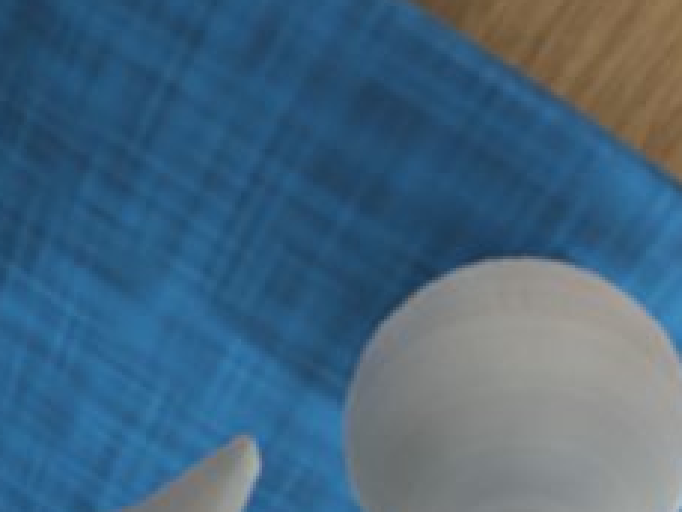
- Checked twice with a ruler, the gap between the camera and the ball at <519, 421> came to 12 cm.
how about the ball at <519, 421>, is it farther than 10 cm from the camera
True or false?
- True
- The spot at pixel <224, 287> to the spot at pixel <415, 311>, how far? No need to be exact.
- 7 cm
